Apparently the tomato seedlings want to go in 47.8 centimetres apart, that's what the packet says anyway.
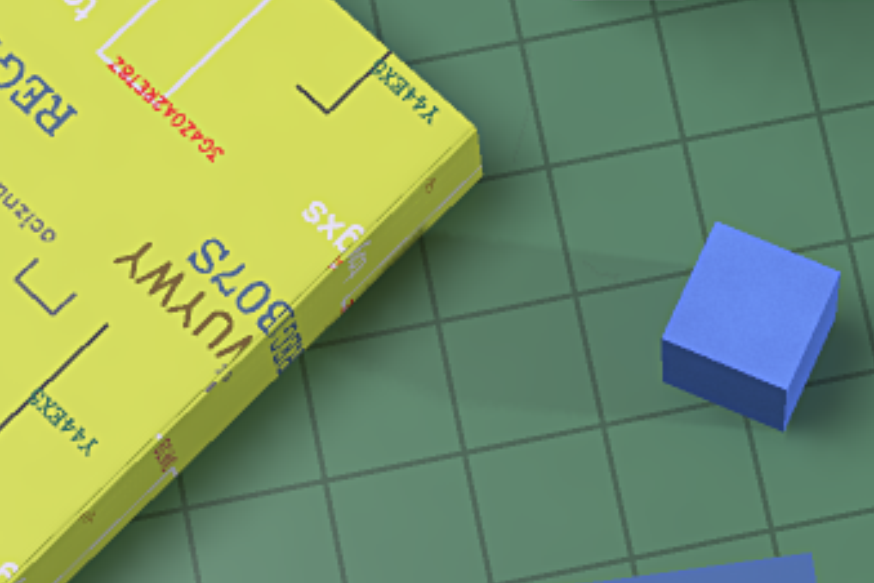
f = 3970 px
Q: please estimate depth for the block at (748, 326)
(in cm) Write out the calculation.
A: Physical size ≈ 3.1 cm
Edge pixels: (681, 297), (814, 353)
Apparent size = √((814 − 681)² + (353 − 297)²) = 144 px
Depth = focal length × physical size ÷ apparent size = 3970 × 3.1 ÷ 144 = 85.5 cm
